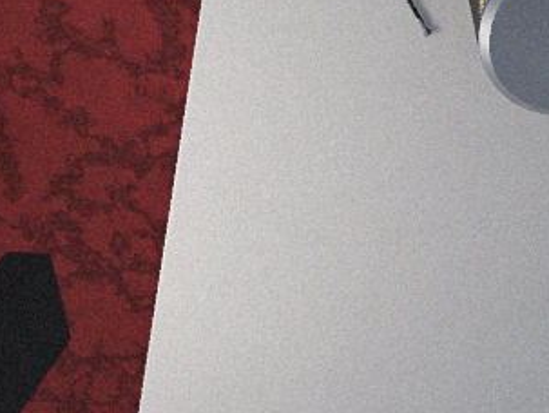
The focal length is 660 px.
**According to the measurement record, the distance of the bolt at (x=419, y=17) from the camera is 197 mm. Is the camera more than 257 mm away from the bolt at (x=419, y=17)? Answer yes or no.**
no

